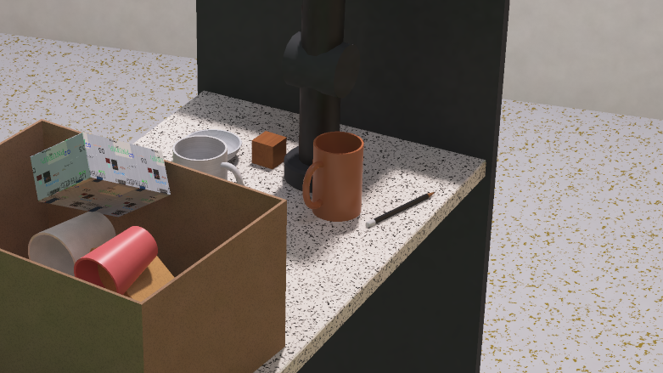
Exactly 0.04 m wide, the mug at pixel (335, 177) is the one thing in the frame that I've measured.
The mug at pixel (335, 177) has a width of 0.04 m.
